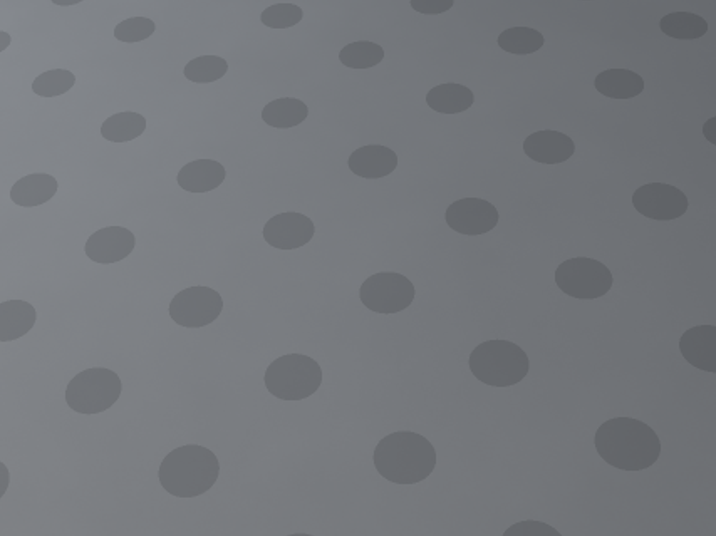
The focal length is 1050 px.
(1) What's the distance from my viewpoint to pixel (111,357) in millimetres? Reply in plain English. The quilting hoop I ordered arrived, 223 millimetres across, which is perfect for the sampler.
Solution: Measured from the camera, pixel (111,357) is 316 millimetres away.
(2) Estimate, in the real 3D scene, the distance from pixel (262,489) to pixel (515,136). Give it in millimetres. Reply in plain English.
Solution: The 3D distance between pixel (262,489) and pixel (515,136) comes to 162 millimetres.
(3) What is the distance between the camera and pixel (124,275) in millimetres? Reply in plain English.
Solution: In camera coordinates, pixel (124,275) has a depth of 338 millimetres.
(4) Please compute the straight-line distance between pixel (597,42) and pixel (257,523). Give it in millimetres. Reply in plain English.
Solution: Straight-line distance, pixel (597,42) to pixel (257,523): 233 millimetres.
